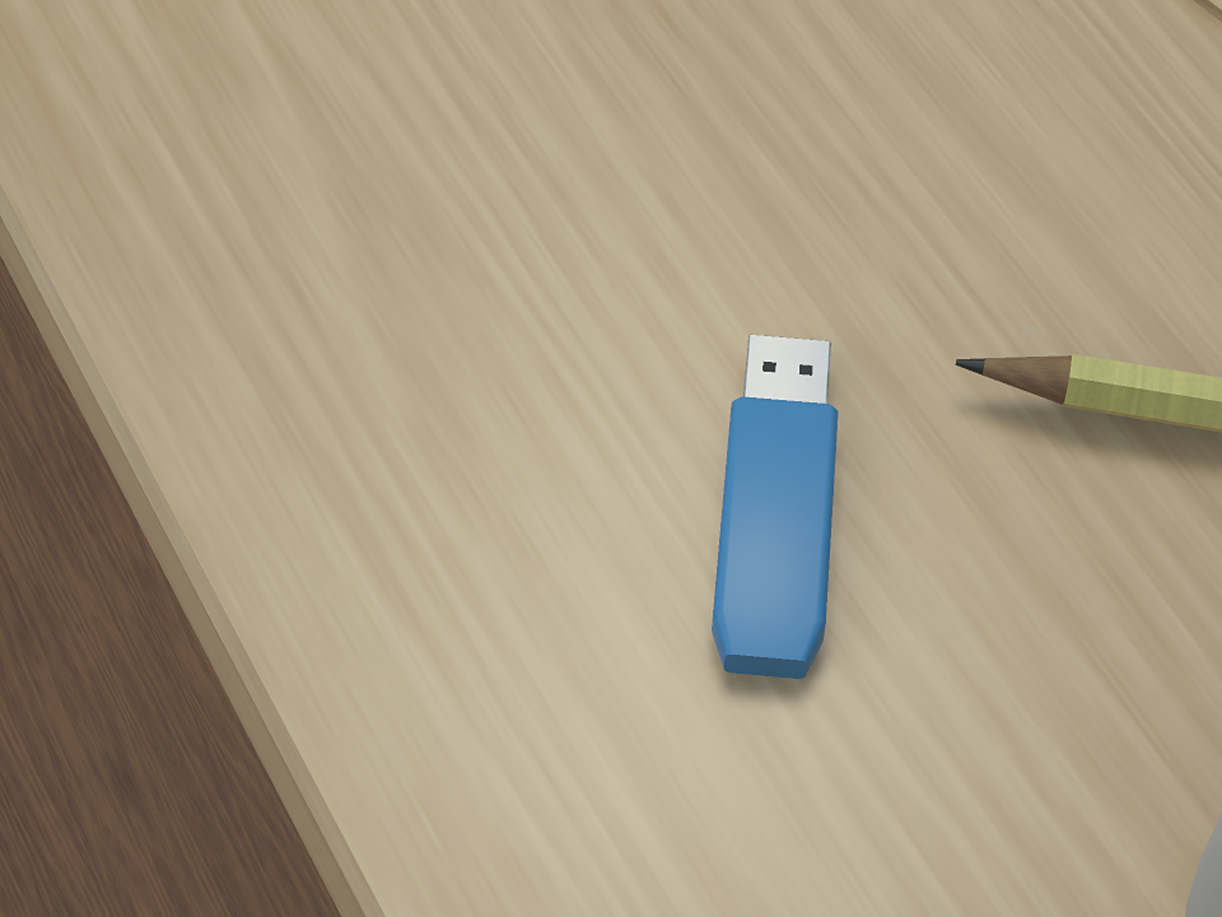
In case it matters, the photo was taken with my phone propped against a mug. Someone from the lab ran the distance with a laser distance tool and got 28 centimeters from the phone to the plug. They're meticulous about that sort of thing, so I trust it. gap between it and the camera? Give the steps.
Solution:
Depth = 28.0 cm, as given
There's nothing to calculate: the depth is 28.0 cm.
